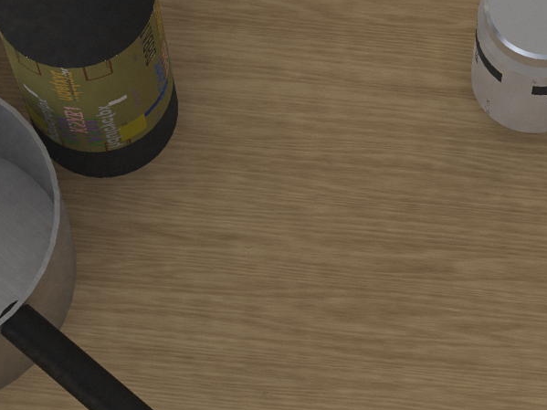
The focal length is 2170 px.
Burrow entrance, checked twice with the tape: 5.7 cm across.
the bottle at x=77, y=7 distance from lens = 109.1 cm
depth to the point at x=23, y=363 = 124.3 cm
